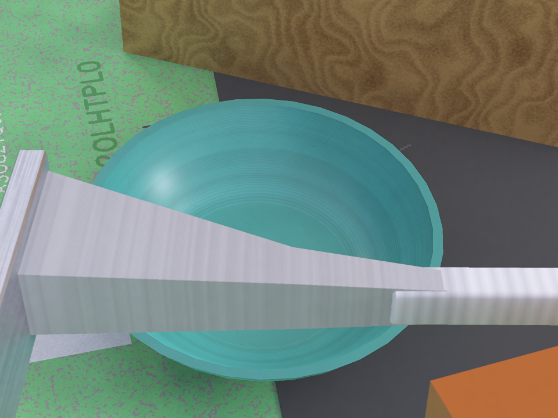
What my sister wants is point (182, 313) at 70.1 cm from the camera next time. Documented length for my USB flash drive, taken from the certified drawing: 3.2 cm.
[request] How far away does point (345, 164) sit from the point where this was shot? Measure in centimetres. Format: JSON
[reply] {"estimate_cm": 34.7}
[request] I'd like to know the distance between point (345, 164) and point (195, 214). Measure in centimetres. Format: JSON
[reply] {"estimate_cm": 5.3}
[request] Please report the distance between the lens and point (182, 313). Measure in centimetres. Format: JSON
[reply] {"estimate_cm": 19.5}
